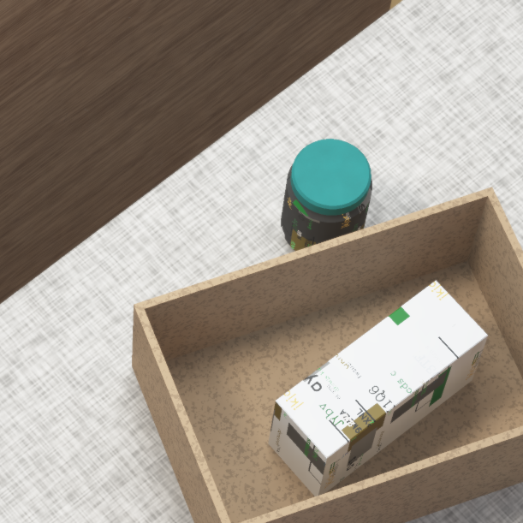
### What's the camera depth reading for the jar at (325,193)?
192 cm

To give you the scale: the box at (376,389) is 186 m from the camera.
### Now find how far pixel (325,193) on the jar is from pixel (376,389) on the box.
17 cm

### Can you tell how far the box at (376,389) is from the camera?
About 186 cm, going by the photo. Is 186 m a typo?

